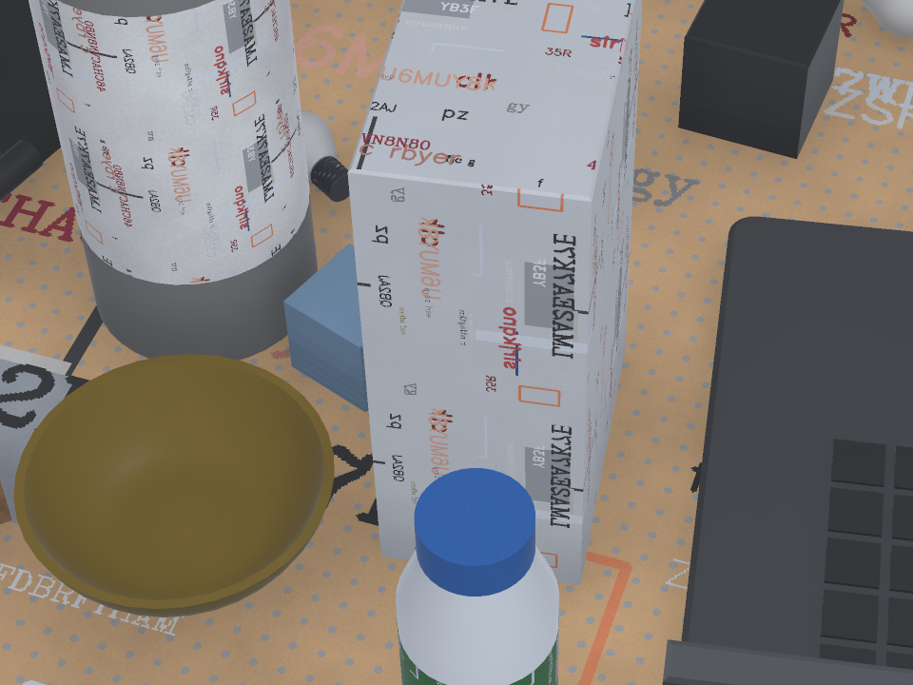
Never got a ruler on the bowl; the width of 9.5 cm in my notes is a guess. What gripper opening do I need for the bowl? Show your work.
Distance from the camera ≈ 65.7 cm
Opposite edges: (24, 538), (328, 433)
Size in the image = √((328 − 24)² + (538 − 433)²) = 322 px
Focal length ≈ 2210 px
Physical size = distance from the camera × size in the image ÷ focal length = 65.7 × 322 ÷ 2210 = 9.6 cm
